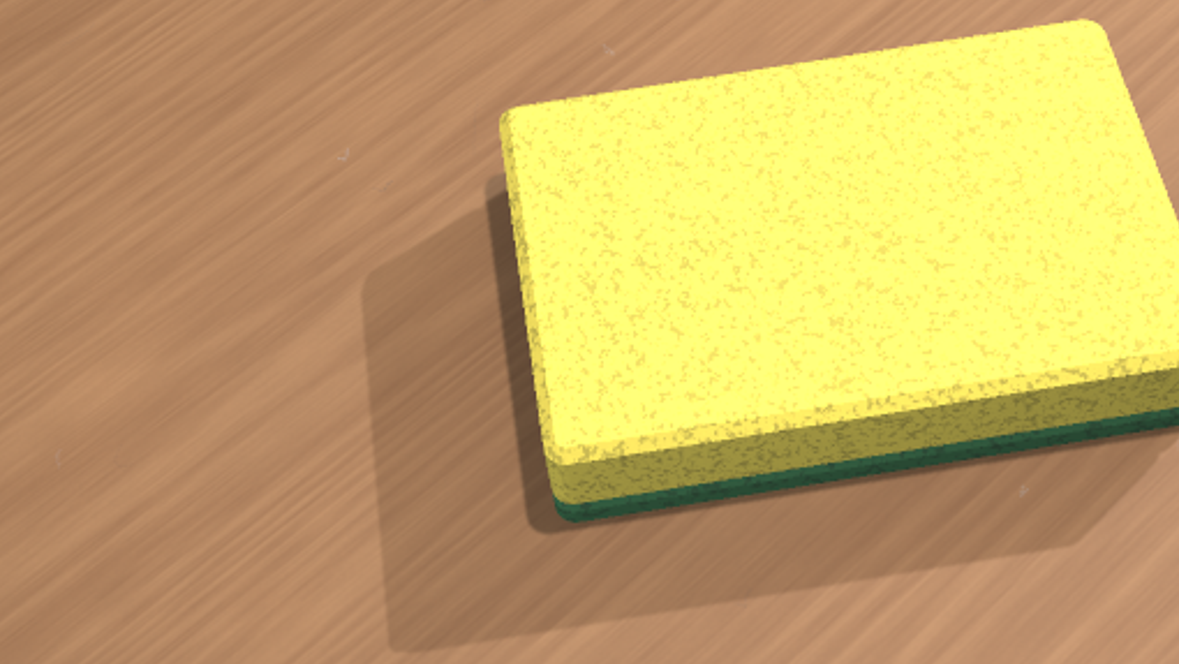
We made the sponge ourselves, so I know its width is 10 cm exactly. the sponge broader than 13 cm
no
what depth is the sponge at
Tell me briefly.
43.7 cm from the camera.
